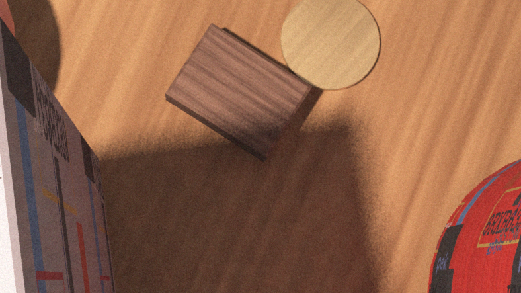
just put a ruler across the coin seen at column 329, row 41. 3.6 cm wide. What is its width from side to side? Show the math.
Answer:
Actual size = 3.6 cm (given)
No estimate is needed, so the answer is 3.6 cm.
